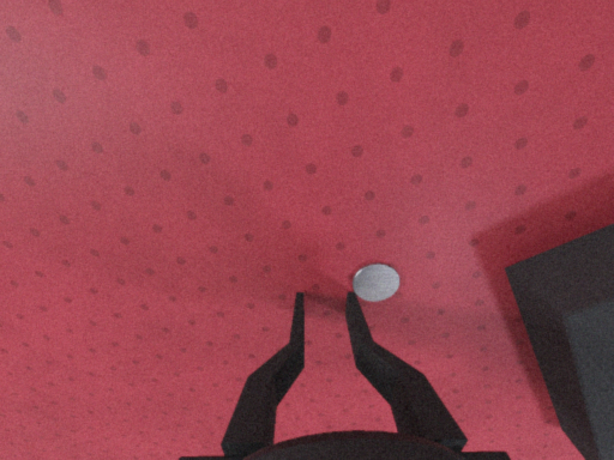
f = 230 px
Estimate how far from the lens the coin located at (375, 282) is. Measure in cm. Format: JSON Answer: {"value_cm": 11.4}
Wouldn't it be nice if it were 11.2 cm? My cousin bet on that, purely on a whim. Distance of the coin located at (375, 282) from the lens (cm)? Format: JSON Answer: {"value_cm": 11.4}
